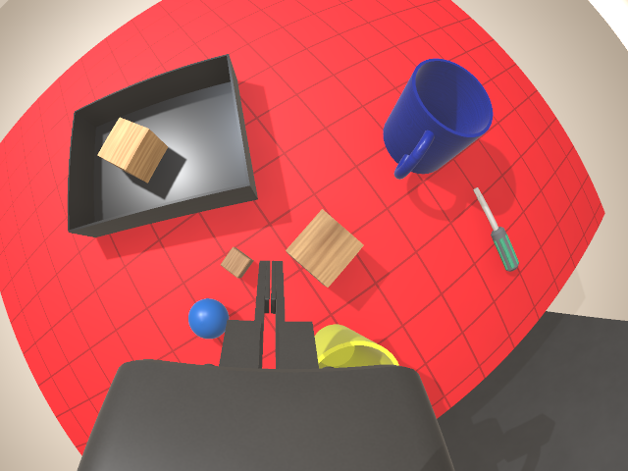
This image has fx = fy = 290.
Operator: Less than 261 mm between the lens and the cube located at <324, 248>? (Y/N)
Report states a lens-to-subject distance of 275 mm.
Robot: N
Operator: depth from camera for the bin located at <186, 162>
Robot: The bin located at <186, 162> sits 329 mm from the camera.
